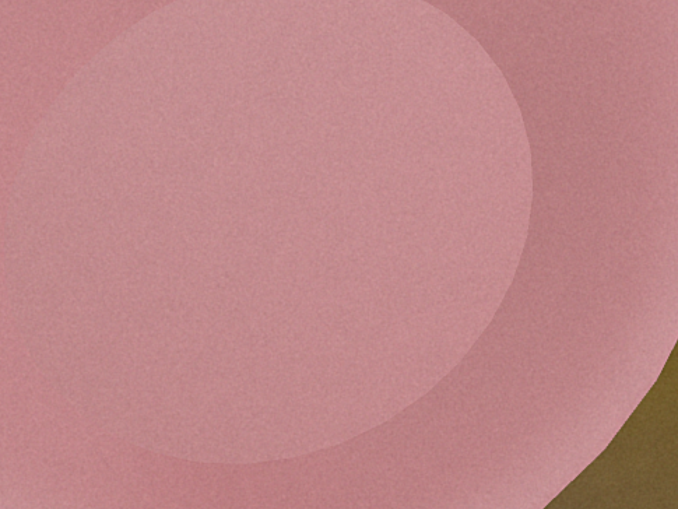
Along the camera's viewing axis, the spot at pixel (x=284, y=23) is 877 millimetres out.
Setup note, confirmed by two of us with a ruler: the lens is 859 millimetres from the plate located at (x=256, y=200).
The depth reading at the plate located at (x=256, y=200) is 859 millimetres.
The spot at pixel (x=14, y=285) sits 865 millimetres from the camera.
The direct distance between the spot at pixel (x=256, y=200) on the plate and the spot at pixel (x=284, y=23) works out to 42 millimetres.
